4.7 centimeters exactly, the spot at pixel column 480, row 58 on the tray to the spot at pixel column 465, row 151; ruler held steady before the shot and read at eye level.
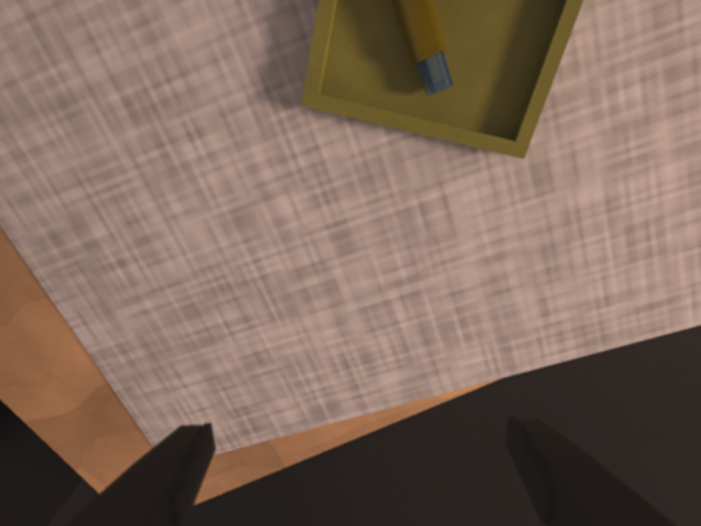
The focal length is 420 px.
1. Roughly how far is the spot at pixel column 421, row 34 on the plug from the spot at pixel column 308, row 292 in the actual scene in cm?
15.9
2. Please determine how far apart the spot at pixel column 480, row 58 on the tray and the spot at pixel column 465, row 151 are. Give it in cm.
4.7
